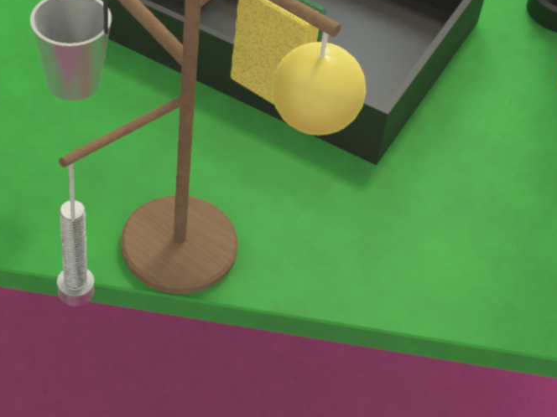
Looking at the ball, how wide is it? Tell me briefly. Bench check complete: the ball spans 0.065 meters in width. 0.065 meters wide.
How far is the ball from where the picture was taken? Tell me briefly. It's 0.825 meters away.
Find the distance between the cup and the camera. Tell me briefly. That's 1.015 meters.
